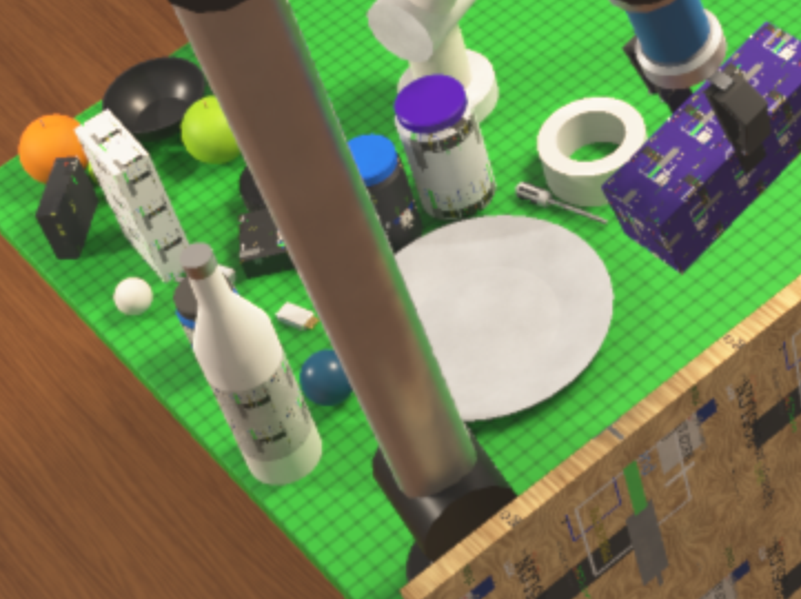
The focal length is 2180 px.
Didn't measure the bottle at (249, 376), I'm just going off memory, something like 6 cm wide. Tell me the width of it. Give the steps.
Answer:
Distance from the camera ≈ 202.8 cm
Edges: (207, 379), (277, 346)
Span in pixels = √((277 - 207)² + (379 - 346)²) = 77 px
True span = distance from the camera · span in pixels / focal length = 202.8 · 77 / 2180 = 7.2 cm
